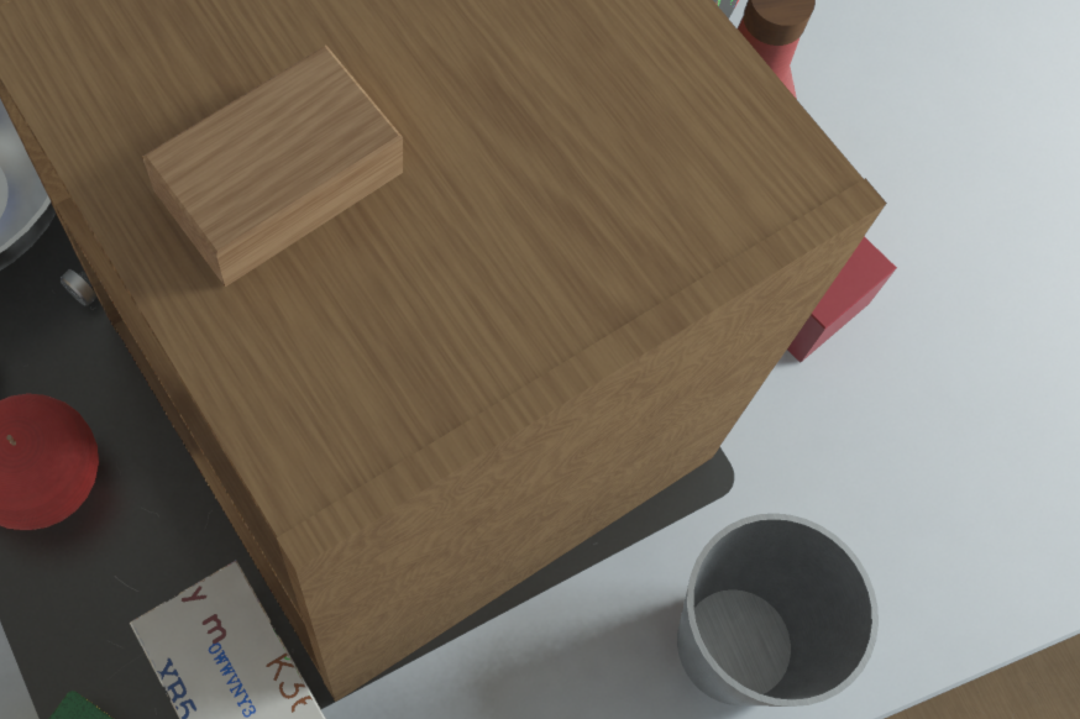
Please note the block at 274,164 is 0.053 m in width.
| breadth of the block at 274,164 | 0.053 m |
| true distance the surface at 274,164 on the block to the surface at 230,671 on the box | 0.311 m |
